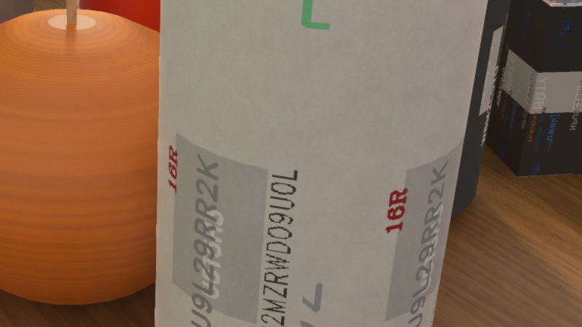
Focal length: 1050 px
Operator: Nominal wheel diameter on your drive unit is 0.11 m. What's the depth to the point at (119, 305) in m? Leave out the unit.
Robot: 0.286
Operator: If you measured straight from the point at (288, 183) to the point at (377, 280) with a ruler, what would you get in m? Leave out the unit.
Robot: 0.03
